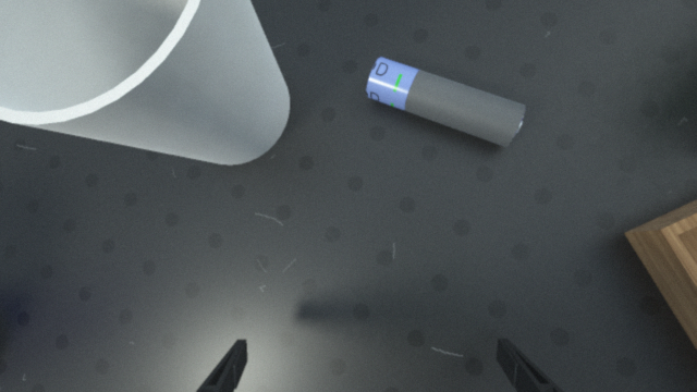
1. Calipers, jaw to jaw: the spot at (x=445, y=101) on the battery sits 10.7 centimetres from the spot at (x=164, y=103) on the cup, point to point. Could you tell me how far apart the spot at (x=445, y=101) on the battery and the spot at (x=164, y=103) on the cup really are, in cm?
10.7 centimetres
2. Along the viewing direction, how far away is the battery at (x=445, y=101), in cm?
16 centimetres
